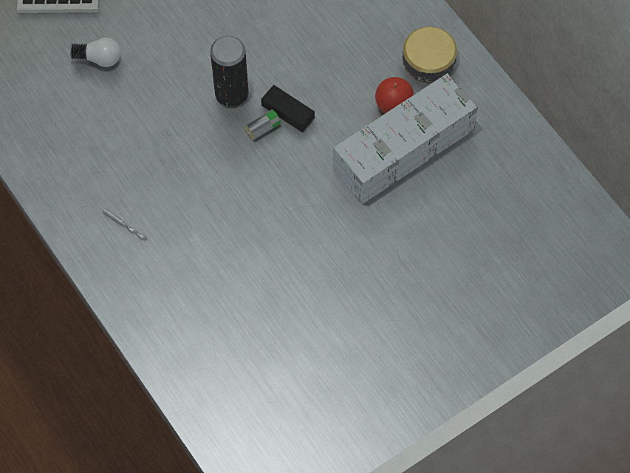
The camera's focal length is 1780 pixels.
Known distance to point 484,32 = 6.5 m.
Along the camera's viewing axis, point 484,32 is 6.5 m out.
